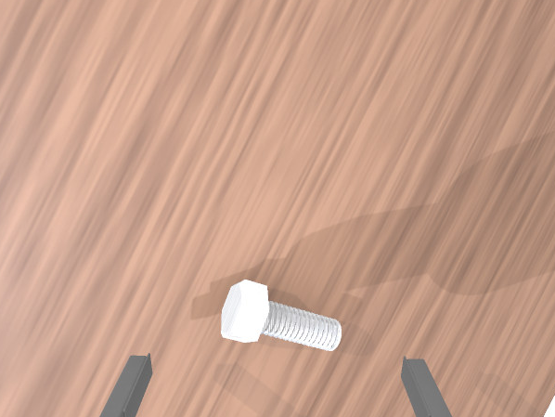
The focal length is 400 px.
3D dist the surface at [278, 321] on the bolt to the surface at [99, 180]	10cm
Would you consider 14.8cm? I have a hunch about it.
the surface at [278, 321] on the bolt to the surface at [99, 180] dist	10cm
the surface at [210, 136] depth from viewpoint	17.8cm
